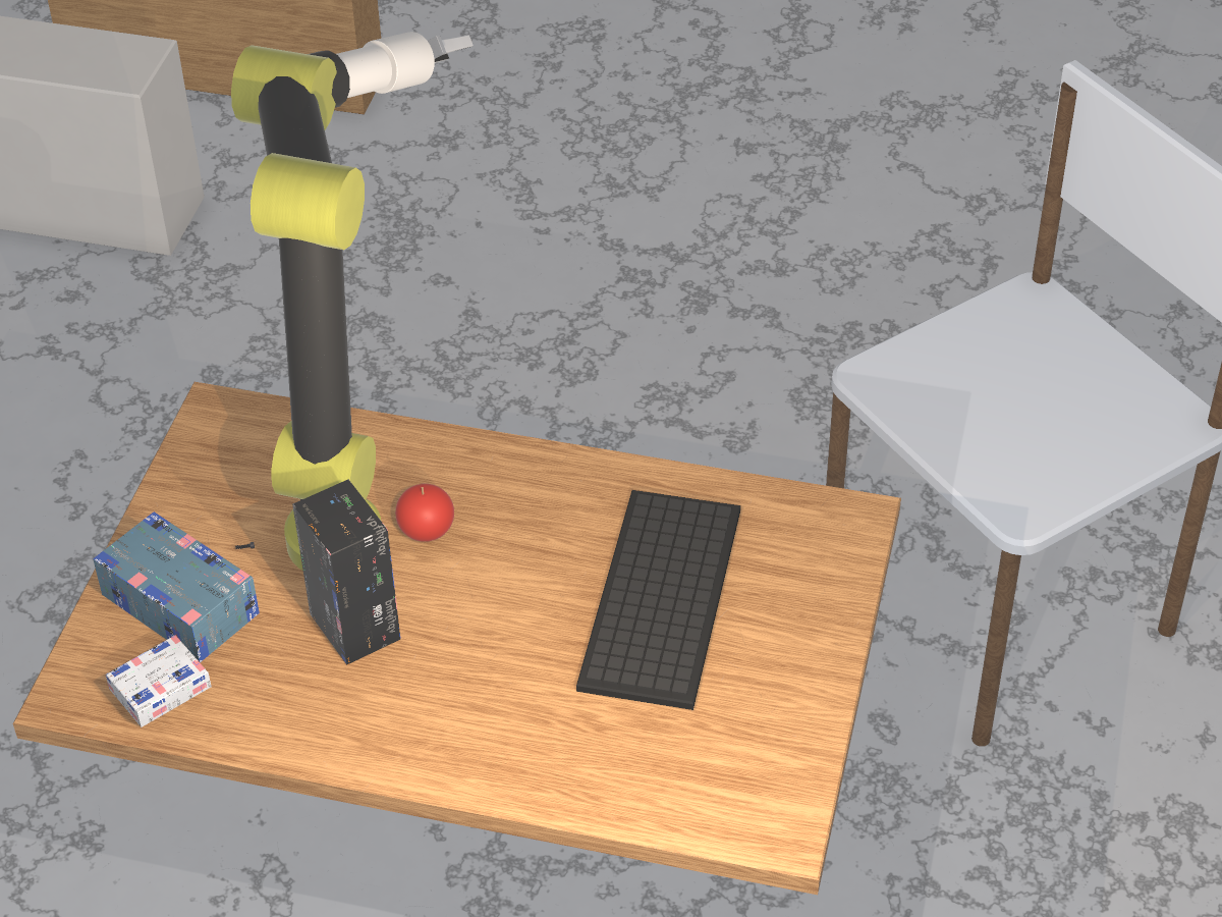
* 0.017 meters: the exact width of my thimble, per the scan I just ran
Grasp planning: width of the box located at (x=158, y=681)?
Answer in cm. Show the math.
Depth ~ 253.8 cm
Edge pixels: (120, 702), (195, 658)
Span in the image = sqrt((195 - 120)**2 + (702 - 658)**2) = 87 px
Focal length ~ 2330 px
Physical span = depth * span in the image / focal length = 253.8 * 87 / 2330 = 9.5 cm
